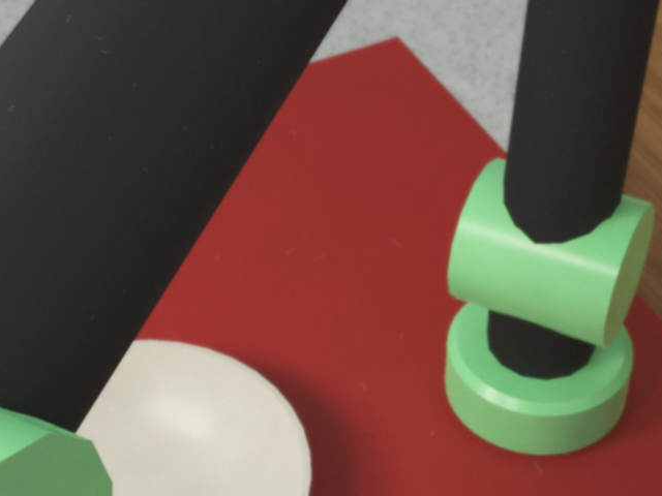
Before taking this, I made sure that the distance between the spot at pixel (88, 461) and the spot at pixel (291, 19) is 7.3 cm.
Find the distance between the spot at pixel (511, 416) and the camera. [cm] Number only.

52.1

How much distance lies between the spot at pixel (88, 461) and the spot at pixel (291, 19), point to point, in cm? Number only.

7.3

